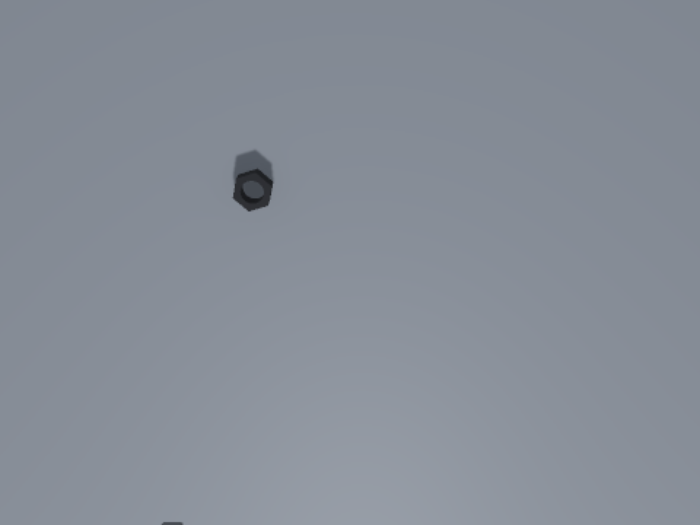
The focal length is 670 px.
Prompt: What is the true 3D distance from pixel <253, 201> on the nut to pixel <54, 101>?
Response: About 5.7 centimetres

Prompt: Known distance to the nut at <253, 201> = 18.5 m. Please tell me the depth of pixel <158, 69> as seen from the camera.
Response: About 17.6 centimetres

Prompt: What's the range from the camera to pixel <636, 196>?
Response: About 18.9 centimetres

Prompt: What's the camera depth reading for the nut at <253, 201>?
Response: That 18.5 m doesn't fit this picture. I'd estimate 18.5 centimetres.

